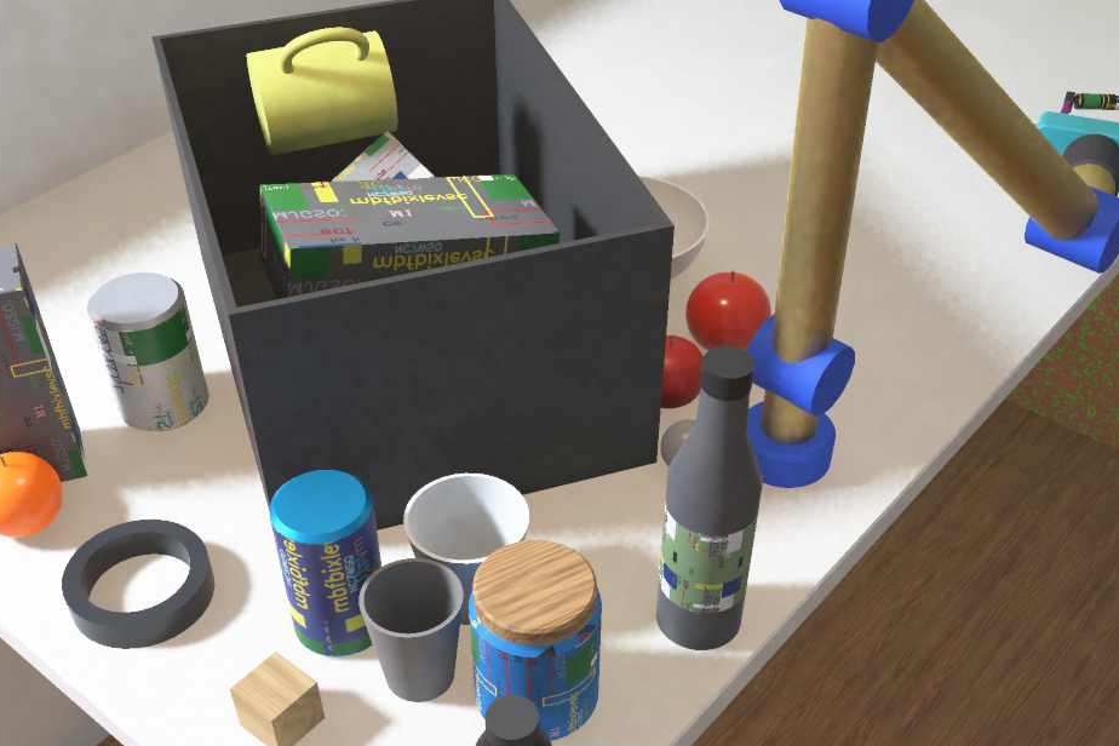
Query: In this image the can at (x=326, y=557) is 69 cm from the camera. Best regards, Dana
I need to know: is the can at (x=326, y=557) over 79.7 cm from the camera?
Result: No
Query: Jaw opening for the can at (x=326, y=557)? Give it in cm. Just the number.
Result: 5.3
